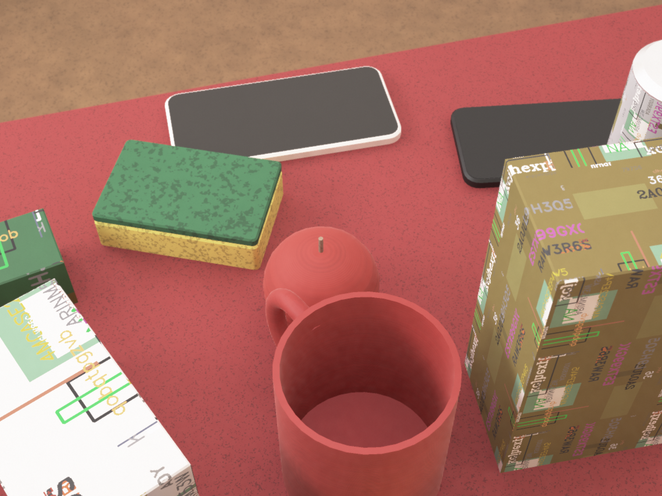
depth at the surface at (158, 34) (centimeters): 217.3
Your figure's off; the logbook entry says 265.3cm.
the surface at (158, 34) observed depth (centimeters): 265.3
